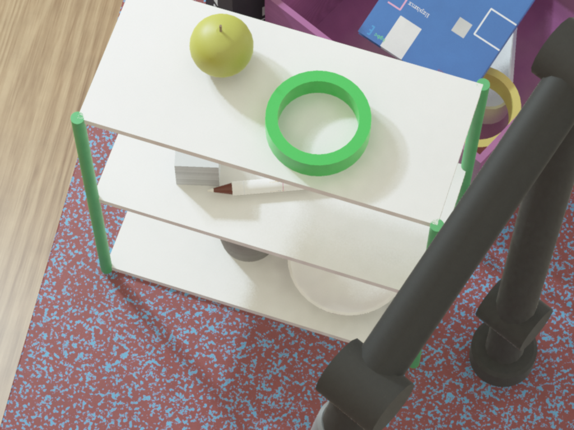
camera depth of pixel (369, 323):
2.26 m
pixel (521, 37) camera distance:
2.42 m
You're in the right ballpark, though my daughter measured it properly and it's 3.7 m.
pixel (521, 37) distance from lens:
3.7 m
